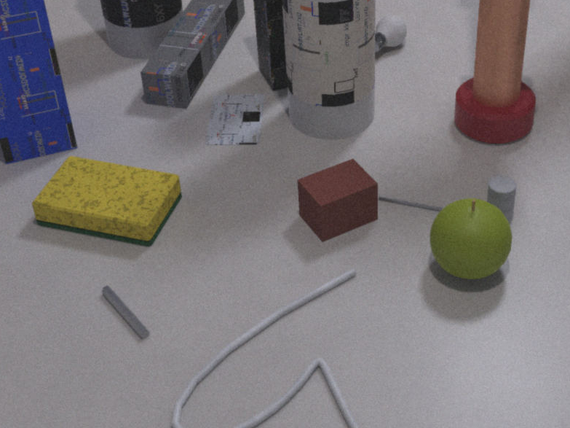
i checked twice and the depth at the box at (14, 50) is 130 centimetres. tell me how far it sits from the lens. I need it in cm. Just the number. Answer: 130
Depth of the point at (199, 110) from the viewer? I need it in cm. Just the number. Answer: 147.1
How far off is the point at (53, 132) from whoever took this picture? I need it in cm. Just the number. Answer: 139
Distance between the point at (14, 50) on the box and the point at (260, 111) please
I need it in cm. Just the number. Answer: 34.2
